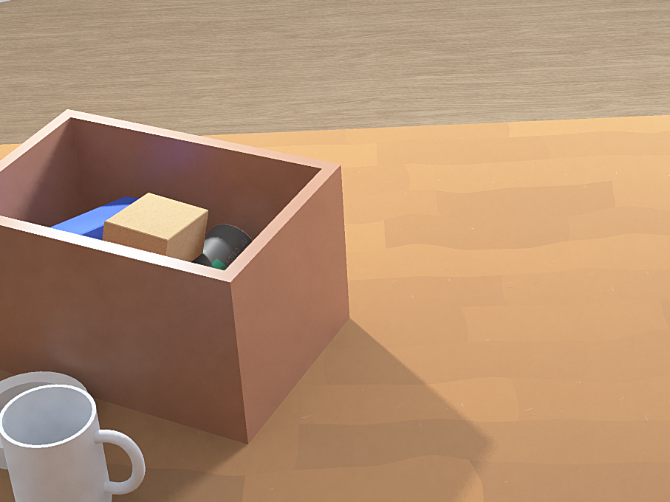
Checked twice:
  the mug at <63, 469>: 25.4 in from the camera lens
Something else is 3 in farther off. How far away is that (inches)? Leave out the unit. 28.4
